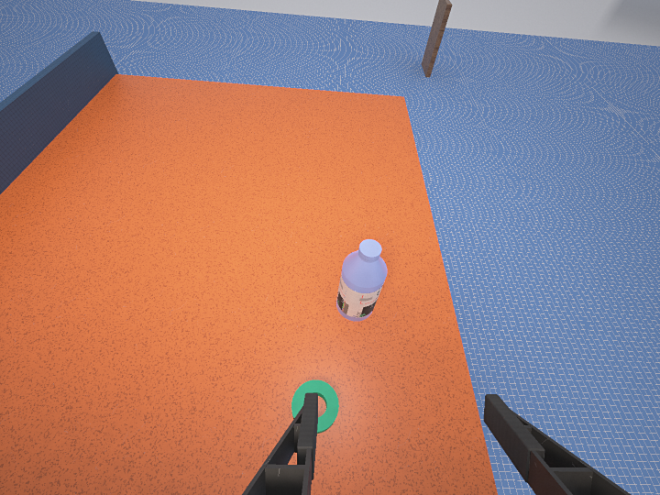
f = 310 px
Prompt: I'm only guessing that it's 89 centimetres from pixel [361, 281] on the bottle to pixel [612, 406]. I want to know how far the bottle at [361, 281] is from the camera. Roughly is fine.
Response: 44 centimetres.

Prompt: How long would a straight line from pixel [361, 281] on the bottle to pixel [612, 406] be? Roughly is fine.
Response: 161 centimetres.

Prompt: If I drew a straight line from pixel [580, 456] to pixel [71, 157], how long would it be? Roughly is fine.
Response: 195 centimetres.

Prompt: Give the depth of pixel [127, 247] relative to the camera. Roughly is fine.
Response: 59 centimetres.

